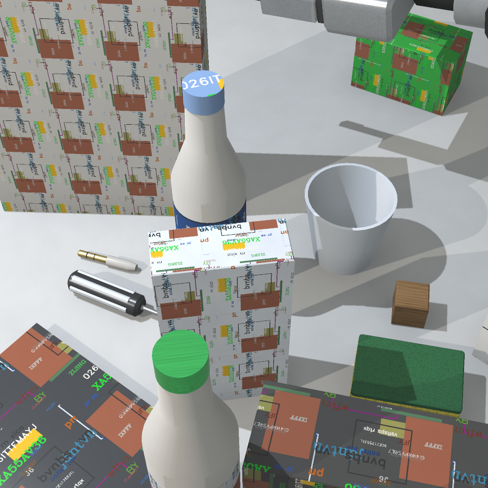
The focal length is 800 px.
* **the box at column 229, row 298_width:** 0.1 metres
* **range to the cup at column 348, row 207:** 0.77 metres
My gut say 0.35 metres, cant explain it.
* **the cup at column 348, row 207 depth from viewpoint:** 0.77 metres
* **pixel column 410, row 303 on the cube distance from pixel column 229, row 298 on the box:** 0.21 metres
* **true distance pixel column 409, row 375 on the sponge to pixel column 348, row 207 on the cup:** 0.19 metres
